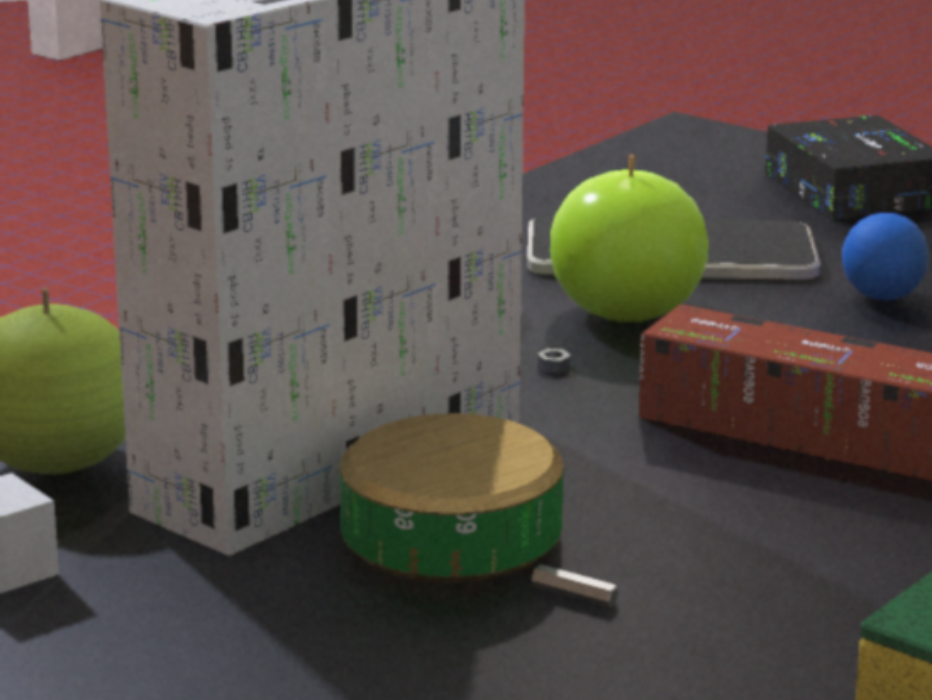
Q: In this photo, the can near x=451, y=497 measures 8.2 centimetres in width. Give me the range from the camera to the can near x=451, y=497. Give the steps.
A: Physical size ~ 8.2 cm (your figure)
Endpoints: (341, 498), (561, 498)
Apparent size = 561 - 341 = 220 px
Focal length ~ 2340 px
Depth = focal length * physical size / apparent size = 2340 * 8.2 / 220 = 87.2 cm
